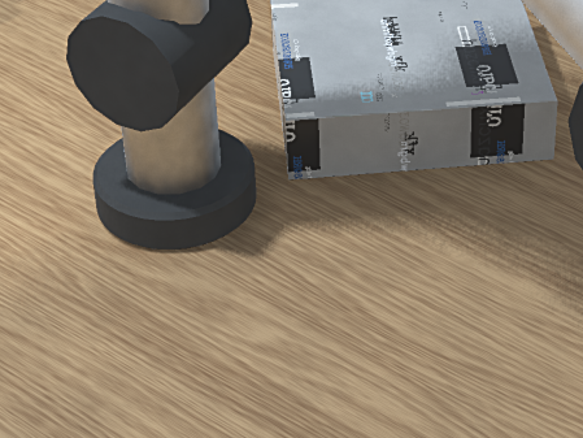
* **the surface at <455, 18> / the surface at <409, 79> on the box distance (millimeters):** 98
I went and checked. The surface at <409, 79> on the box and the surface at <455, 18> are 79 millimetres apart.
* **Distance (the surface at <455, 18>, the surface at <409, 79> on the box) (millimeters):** 79
